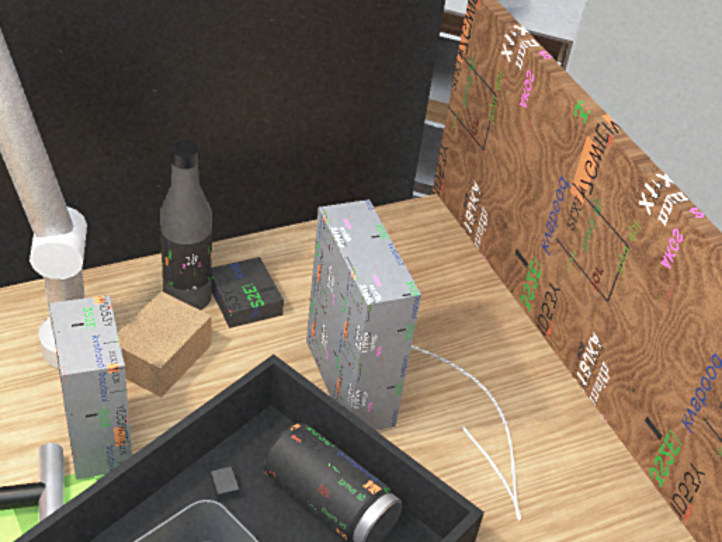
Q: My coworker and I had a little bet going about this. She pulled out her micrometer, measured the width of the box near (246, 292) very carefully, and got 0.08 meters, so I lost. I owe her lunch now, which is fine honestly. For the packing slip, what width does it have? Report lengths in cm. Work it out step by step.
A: Actual size ≈ 8.0 cm, as given
There's nothing to calculate: the width is 8.0 cm.
